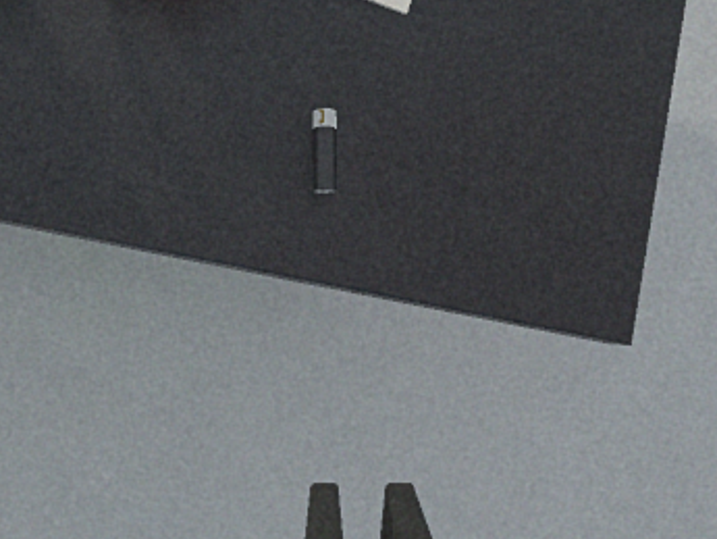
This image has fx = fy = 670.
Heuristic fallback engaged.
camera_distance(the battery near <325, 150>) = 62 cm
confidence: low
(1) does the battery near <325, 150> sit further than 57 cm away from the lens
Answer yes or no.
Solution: No.
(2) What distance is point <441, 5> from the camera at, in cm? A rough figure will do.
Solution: About 45 cm.
